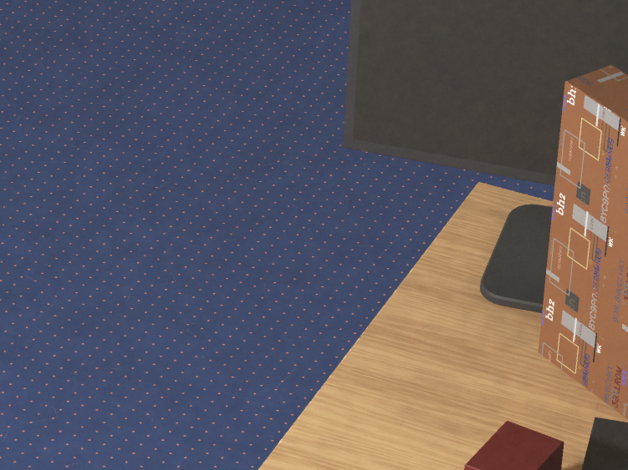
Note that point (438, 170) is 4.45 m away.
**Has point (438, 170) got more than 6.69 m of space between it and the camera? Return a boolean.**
False

